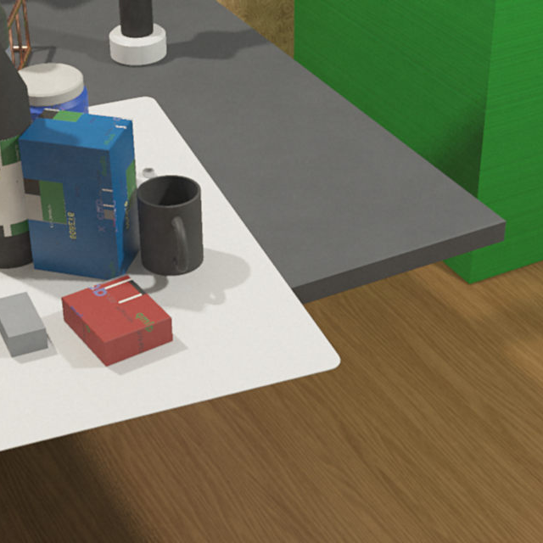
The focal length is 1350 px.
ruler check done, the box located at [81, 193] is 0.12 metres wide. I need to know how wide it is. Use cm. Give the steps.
Real size ≈ 12.0 cm, as given
Answer: 12.0 cm
